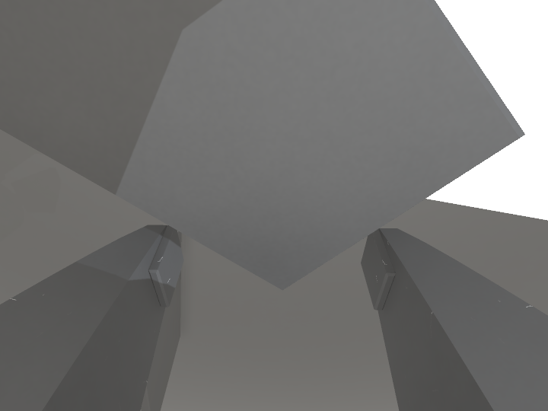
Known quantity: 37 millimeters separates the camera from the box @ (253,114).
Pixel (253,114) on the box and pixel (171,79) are 10 millimeters apart.
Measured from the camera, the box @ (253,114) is 37 millimeters away.
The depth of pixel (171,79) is 35 millimeters.
